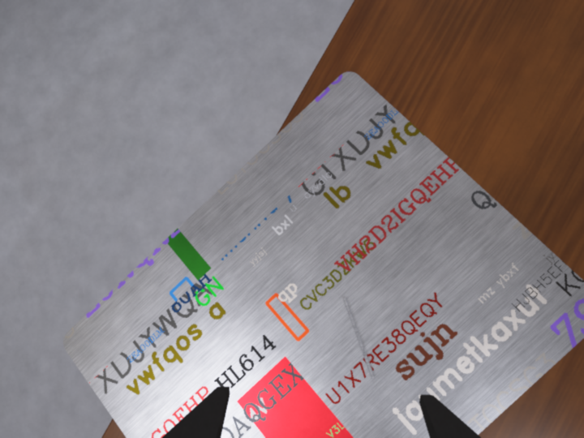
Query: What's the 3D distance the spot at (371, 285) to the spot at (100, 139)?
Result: Around 1033 mm
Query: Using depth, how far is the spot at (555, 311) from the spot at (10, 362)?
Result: Around 1267 mm
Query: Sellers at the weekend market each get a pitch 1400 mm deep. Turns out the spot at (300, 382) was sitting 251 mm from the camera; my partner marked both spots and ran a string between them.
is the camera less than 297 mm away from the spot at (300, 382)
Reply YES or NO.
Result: YES
